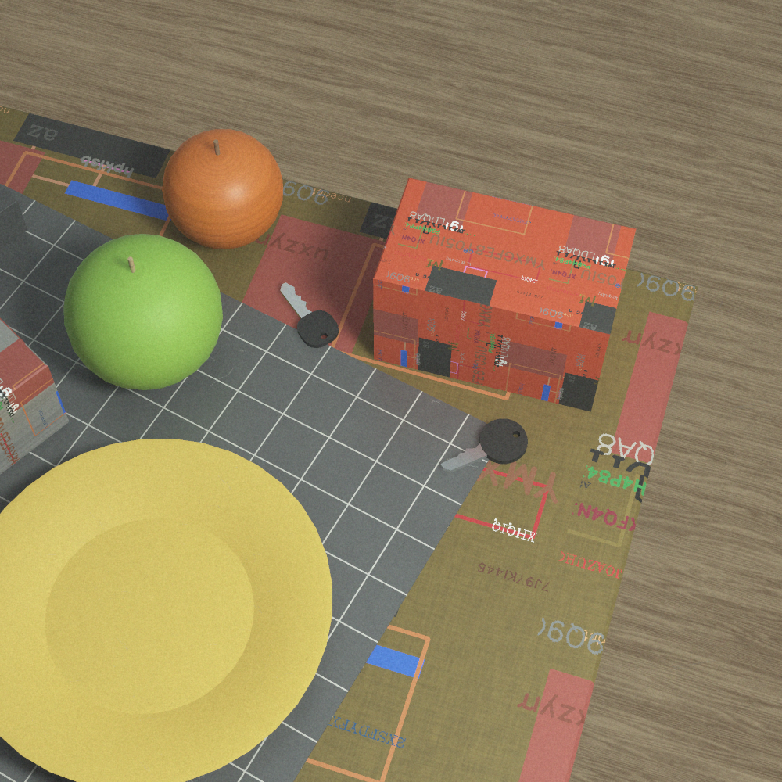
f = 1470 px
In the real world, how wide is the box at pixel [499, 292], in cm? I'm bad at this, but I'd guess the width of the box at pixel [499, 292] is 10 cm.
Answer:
The span of the box at pixel [499, 292] from edge to edge is 12cm.
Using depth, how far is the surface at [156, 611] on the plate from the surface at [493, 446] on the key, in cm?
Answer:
Measured in 3D, the distance from the surface at [156, 611] on the plate to the surface at [493, 446] on the key is 19.2cm.
